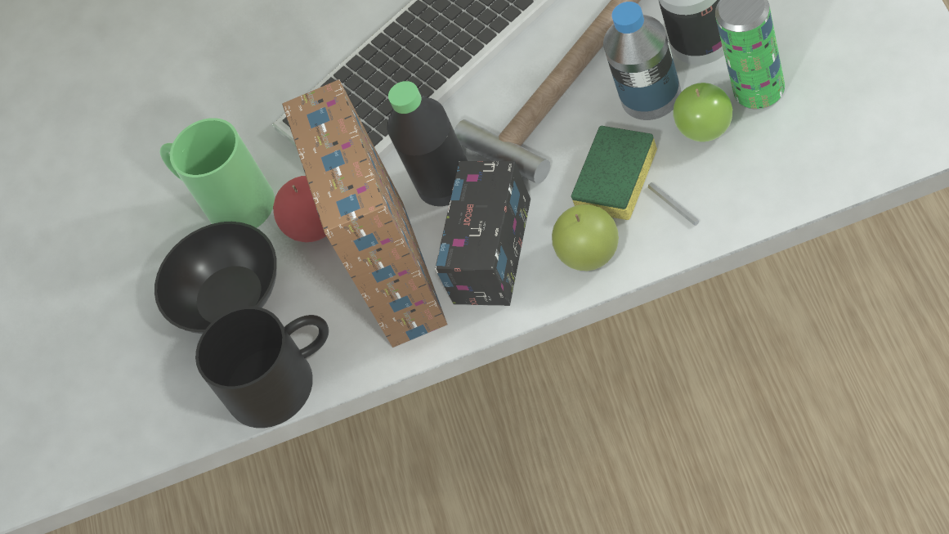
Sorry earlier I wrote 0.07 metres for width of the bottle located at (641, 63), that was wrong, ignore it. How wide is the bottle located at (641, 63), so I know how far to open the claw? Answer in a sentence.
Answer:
The span of the bottle located at (641, 63) from edge to edge is 0.06 metres.
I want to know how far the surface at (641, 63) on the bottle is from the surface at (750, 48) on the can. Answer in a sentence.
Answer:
The distance from the surface at (641, 63) on the bottle to the surface at (750, 48) on the can is 0.11 metres.
